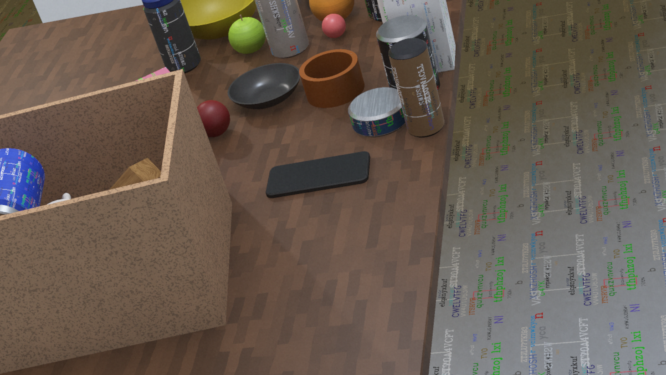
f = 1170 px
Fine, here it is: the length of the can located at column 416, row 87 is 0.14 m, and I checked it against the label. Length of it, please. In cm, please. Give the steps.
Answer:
True size = 14.0 cm, as given
So the length is 14.0 cm.
